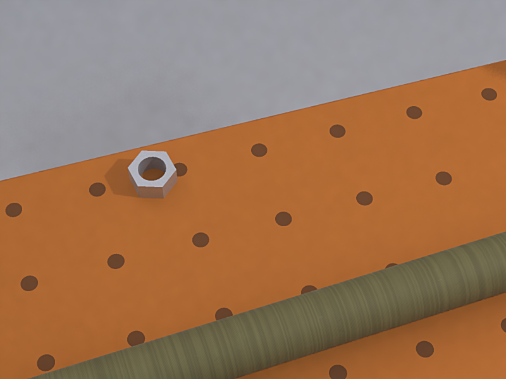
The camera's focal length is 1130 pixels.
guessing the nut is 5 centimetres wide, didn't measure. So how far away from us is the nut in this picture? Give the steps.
True span ≈ 2.2 cm
Edge pixels: (128, 173), (176, 175)
Span in pixels = √((176 - 128)² + (175 - 173)²) = 48 px
Distance = focal length · true span / span in pixels = 1130 · 2.2 / 48 = 51.8 cm
